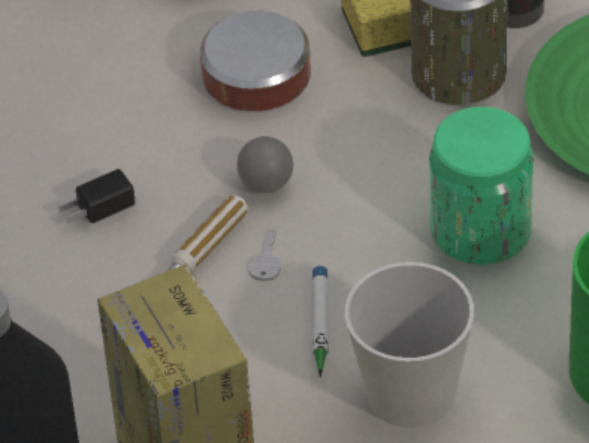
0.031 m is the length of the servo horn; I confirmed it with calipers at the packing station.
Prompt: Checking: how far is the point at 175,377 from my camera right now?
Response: 1.9 m.

